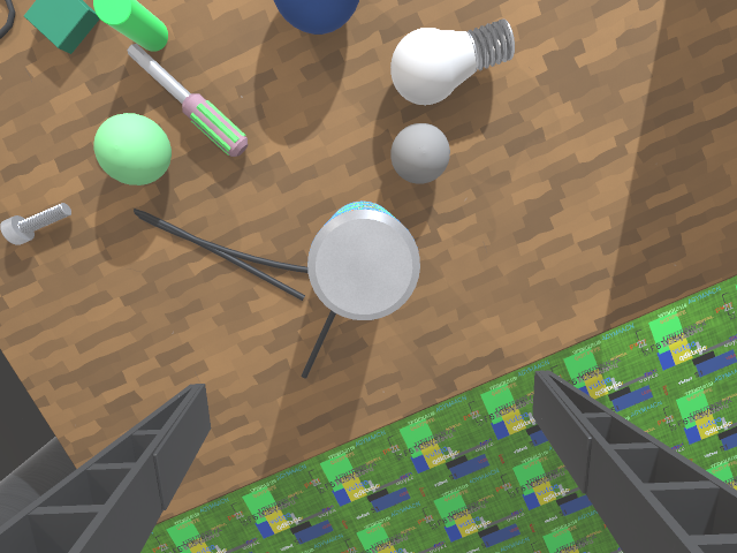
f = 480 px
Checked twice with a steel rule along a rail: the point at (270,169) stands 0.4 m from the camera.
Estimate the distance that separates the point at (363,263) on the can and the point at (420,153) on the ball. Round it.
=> Straight line: 0.14 m.
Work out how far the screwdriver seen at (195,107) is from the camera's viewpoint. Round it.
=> 0.37 m from the camera.
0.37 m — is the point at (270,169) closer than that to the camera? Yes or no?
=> No.
